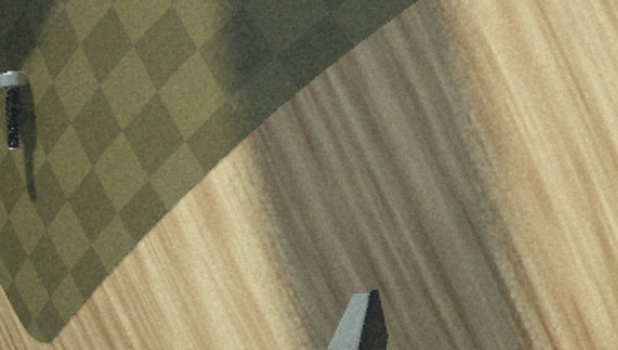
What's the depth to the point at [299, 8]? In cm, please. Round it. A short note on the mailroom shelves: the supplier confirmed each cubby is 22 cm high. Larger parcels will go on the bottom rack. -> 13
